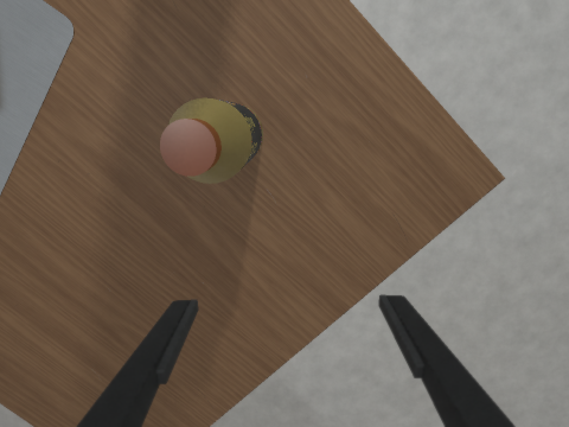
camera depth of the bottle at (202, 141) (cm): 17.9
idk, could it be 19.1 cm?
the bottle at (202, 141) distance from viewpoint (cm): 17.9
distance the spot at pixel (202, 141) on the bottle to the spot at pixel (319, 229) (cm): 17.9
